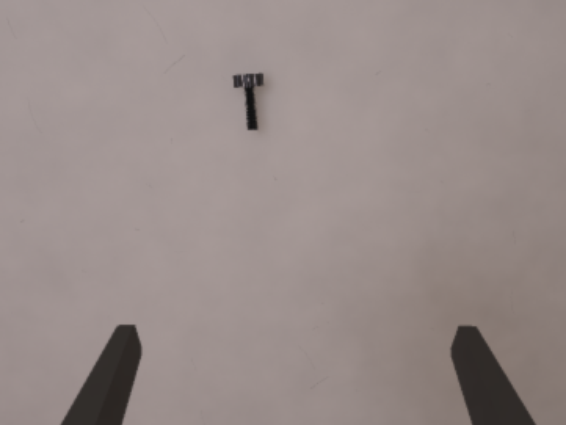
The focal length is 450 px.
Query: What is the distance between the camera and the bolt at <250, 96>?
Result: 361 millimeters
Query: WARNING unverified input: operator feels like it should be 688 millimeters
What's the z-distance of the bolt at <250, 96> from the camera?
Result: 361 millimeters
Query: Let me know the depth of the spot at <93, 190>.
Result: 390 millimeters
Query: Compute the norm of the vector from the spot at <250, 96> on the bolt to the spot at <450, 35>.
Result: 174 millimeters
